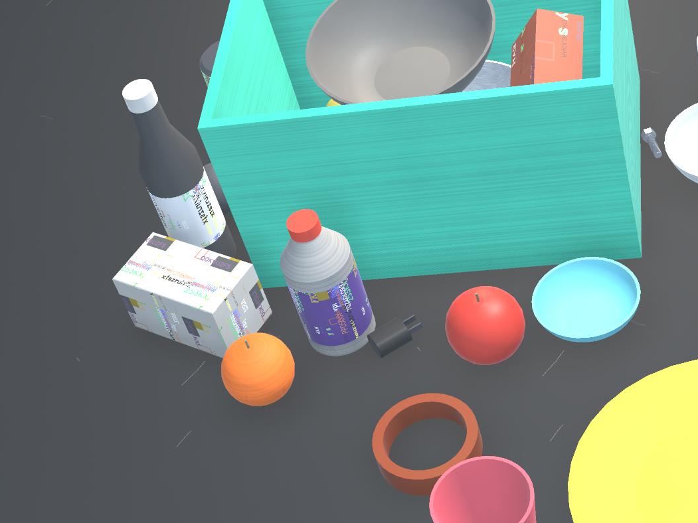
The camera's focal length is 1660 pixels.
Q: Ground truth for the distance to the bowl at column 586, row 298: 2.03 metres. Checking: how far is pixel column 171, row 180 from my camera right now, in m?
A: Roughly 2.1 metres
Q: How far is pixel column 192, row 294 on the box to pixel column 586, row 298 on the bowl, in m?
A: Roughly 0.49 metres
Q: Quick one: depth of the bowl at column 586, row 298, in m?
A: 2.03 metres
